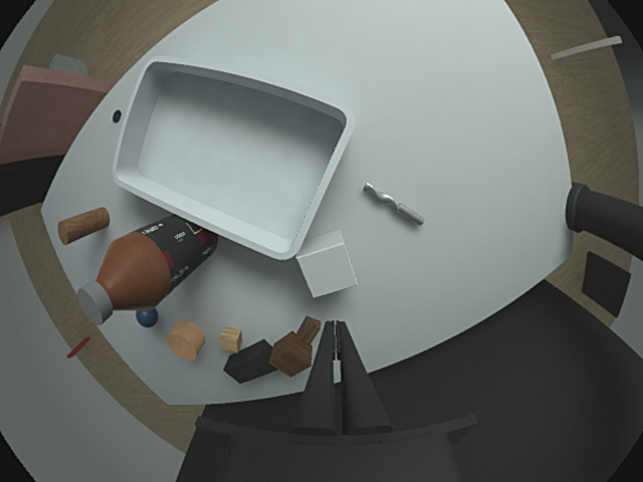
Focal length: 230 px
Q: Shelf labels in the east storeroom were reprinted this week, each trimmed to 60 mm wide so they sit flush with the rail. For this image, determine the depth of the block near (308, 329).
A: Approximately 285 mm
